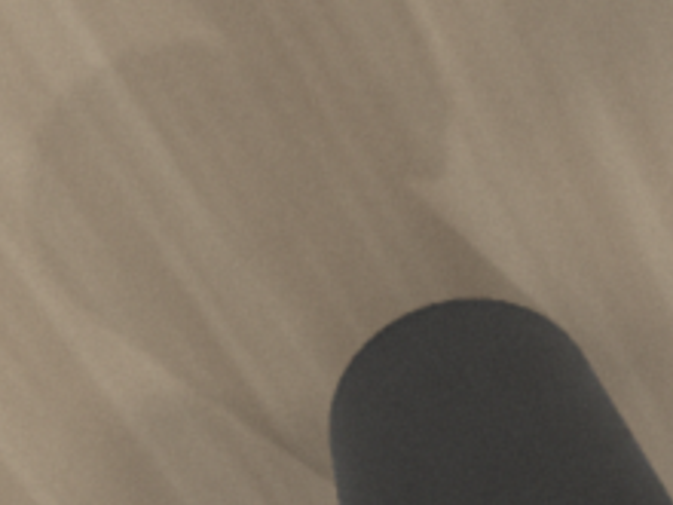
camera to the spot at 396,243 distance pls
14.8 cm

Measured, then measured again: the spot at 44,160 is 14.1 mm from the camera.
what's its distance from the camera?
That 14.1 mm doesn't fit this picture. I'd estimate 14.1 cm.

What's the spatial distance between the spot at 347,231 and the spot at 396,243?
0.6 cm

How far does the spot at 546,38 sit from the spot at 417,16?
1.4 cm

